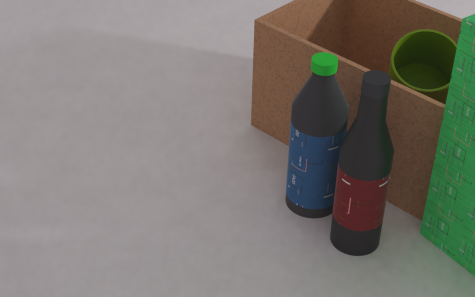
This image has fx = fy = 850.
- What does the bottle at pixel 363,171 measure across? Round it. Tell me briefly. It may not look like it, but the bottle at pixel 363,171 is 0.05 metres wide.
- 0.05 metres
